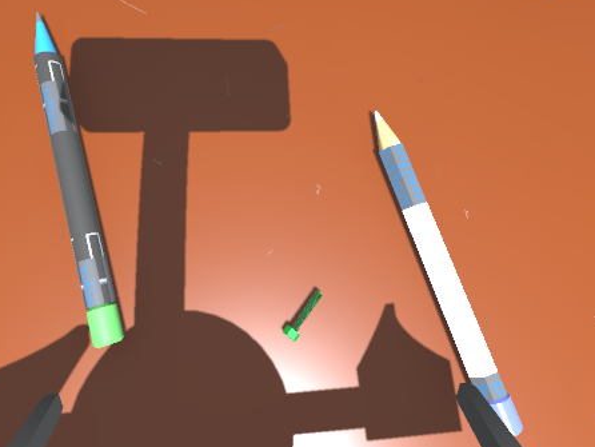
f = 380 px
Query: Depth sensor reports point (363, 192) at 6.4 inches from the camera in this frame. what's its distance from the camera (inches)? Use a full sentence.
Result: Point (363, 192) has a depth from the camera of 6.4 inches.
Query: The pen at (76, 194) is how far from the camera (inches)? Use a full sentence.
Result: The depth of the pen at (76, 194) is 5.2 inches.
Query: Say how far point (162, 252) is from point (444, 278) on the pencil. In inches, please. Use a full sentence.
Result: Measured point to point, point (444, 278) on the pencil and point (162, 252) are 4.2 inches apart.
